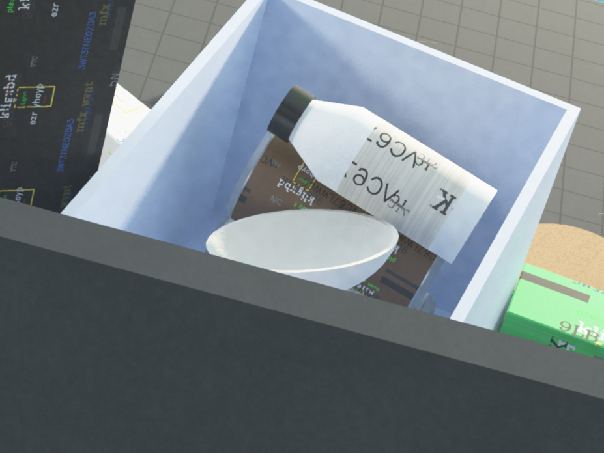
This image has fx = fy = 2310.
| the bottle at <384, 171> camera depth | 1.24 meters. |
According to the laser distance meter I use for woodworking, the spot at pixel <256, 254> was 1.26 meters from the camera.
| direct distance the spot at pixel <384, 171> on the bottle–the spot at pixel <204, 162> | 0.16 meters. |
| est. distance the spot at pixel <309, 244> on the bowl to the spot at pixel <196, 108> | 0.1 meters. |
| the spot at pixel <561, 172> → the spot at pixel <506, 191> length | 0.22 meters. |
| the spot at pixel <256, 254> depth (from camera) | 1.26 meters. |
